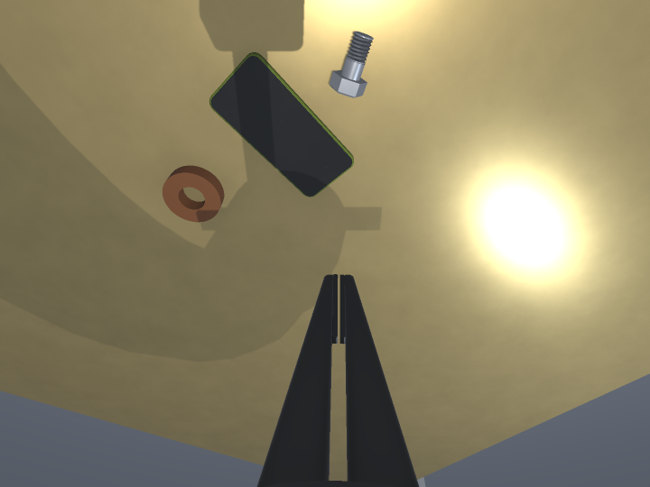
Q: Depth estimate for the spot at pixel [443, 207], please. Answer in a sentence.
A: The distance between the lens and the spot at pixel [443, 207] is 47.6 centimeters.
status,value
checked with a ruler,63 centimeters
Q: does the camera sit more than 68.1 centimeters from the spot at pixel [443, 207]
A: no
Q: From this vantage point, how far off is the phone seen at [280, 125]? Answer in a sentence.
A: The phone seen at [280, 125] is at a depth of 53.7 centimeters.
